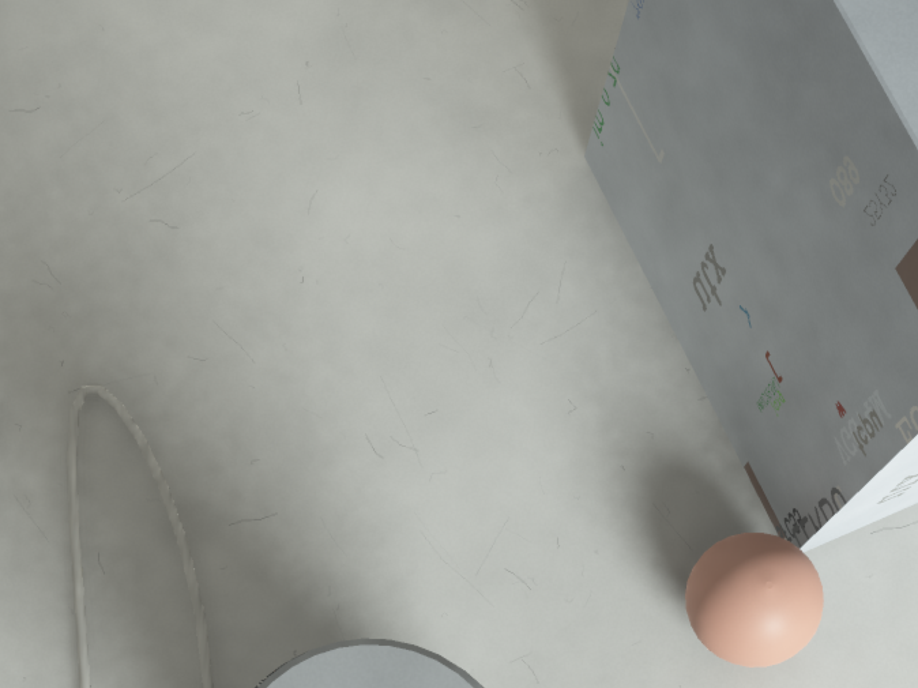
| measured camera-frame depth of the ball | 54.4 centimeters |
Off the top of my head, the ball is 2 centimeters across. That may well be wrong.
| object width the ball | 4.2 centimeters |
